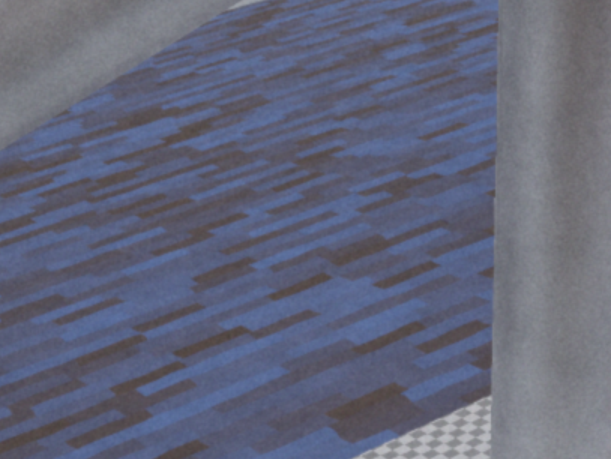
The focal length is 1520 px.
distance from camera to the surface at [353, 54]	4693 mm.
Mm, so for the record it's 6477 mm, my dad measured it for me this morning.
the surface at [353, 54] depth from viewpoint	6477 mm.
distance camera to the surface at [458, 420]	1273 mm.
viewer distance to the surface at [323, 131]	5504 mm.
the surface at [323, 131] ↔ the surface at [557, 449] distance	4781 mm.
